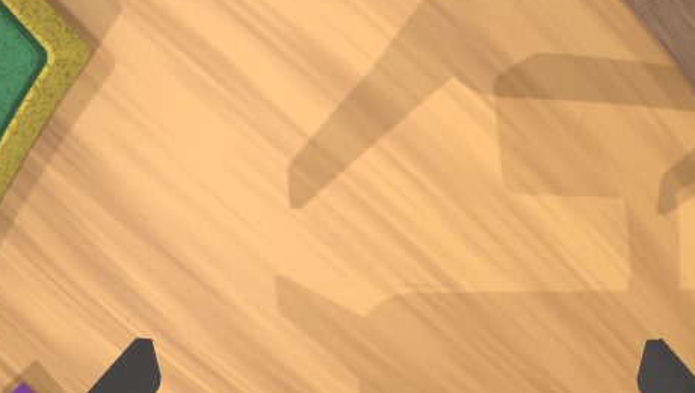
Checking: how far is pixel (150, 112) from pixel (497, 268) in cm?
Estimated: 10.4 cm.
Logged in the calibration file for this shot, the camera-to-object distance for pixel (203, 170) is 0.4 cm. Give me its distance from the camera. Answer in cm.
That 0.4 cm doesn't fit this picture. I'd estimate 14.3 cm.
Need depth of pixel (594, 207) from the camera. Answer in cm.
I'd estimate 13.5 cm.
